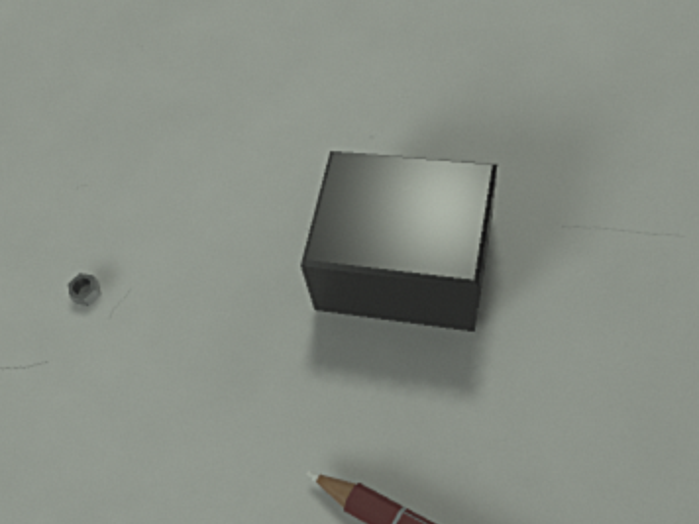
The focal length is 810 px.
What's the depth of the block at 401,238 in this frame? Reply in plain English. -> The distance between the lens and the block at 401,238 is 0.237 m.
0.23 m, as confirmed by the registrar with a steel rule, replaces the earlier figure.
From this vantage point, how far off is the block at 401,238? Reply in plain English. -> Measured from the camera, the block at 401,238 is 0.23 m away.
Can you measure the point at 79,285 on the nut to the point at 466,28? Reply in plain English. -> Straight-line distance, the point at 79,285 on the nut to the point at 466,28: 0.167 m.
